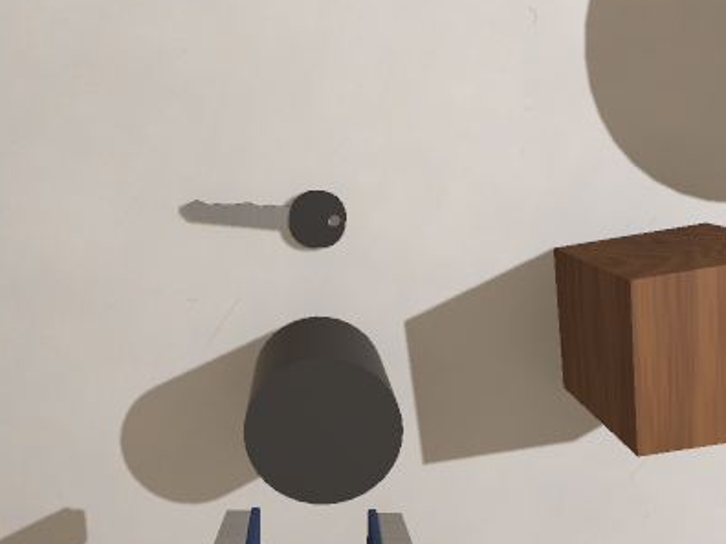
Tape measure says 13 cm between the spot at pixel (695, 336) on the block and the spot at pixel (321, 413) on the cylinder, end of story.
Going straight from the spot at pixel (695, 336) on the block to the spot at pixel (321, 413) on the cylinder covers 13 cm.
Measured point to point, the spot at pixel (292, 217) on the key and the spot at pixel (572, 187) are 12 cm apart.
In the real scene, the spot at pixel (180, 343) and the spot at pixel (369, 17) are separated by 16 cm, point to point.
